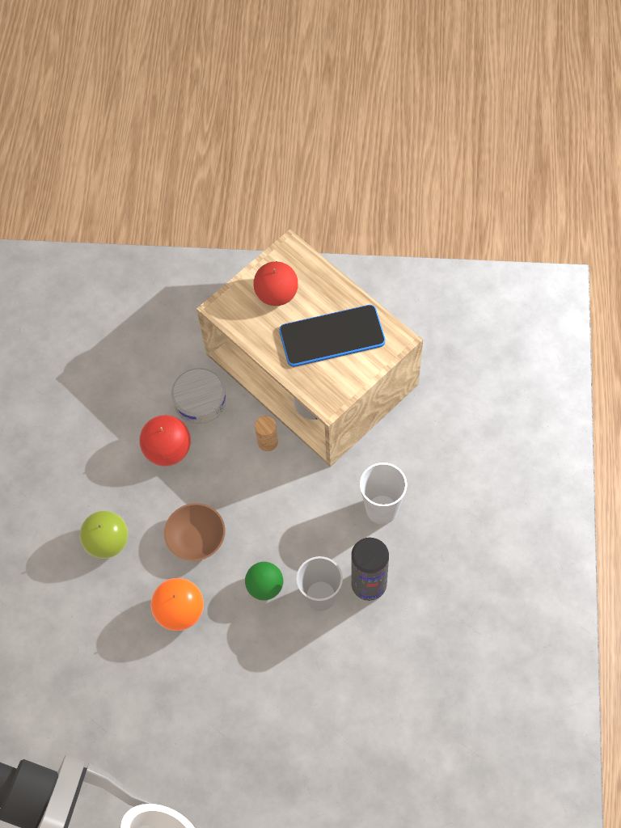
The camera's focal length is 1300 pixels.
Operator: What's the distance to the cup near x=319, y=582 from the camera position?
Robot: The camera sees the cup near x=319, y=582 at a depth of 1.94 metres.
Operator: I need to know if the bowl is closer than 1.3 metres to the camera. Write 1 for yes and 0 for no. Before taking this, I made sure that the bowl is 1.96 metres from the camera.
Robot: 0.
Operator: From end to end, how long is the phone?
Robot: Along its longest axis, the phone measures 0.15 metres.
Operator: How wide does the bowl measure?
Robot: Edge to edge, the bowl spans 0.09 metres.
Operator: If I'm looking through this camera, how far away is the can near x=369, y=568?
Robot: Measured from the camera, the can near x=369, y=568 is 1.79 metres away.
